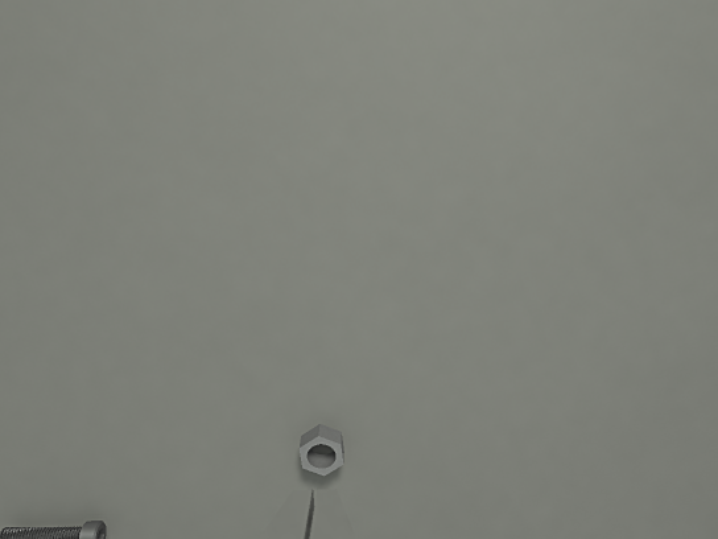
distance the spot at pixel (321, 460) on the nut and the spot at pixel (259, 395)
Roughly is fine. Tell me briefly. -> About 3 cm.
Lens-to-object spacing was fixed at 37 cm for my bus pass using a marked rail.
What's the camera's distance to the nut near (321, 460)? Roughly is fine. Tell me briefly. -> 18 cm.
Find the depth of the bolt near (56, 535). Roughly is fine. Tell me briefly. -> About 19 cm.
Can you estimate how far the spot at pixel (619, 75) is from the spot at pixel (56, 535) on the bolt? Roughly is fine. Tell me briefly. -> 22 cm
